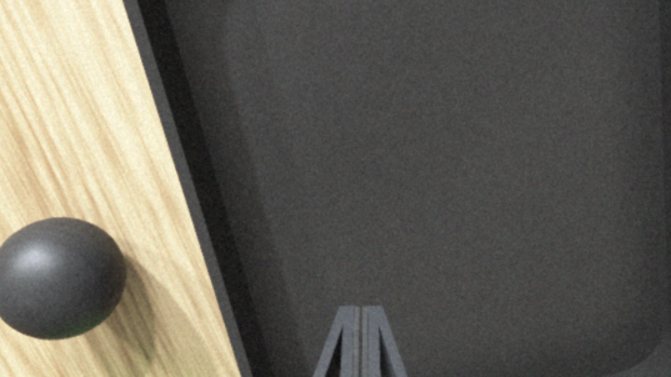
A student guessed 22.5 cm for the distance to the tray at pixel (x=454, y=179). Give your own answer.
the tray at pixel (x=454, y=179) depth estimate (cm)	18.8
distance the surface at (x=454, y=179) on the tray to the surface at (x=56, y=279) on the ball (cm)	12.9
